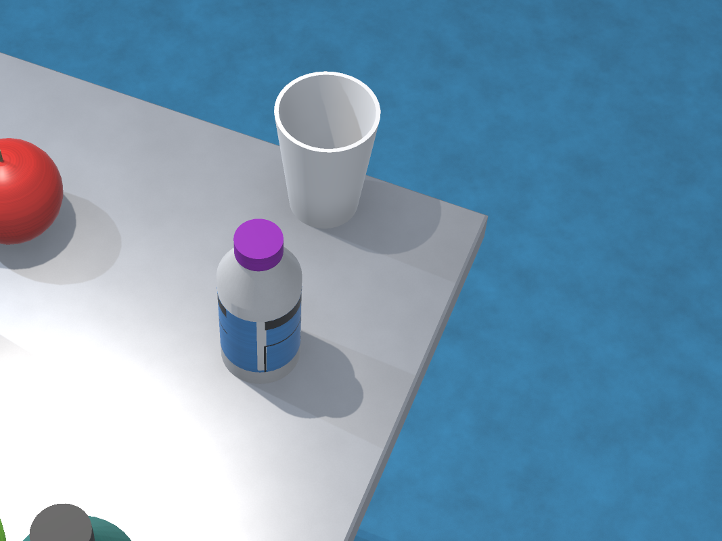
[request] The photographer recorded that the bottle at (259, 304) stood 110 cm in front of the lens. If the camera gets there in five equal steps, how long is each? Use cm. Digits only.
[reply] 22
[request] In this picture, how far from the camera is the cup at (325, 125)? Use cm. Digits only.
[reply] 126.6
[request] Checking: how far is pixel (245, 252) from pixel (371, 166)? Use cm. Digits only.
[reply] 162.7
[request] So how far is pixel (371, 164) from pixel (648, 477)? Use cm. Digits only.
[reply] 75.8
